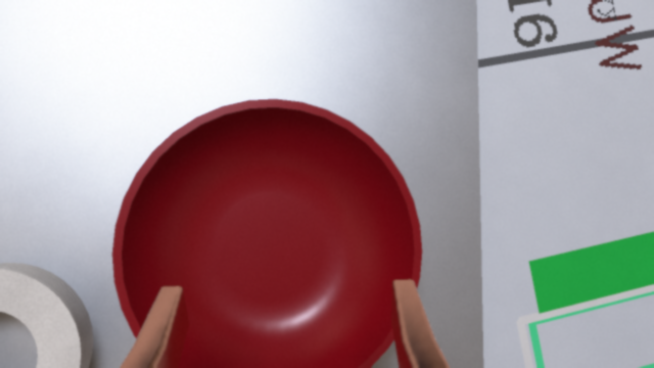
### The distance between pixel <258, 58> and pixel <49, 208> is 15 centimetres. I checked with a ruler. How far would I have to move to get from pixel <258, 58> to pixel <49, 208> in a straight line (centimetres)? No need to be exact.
15 centimetres.

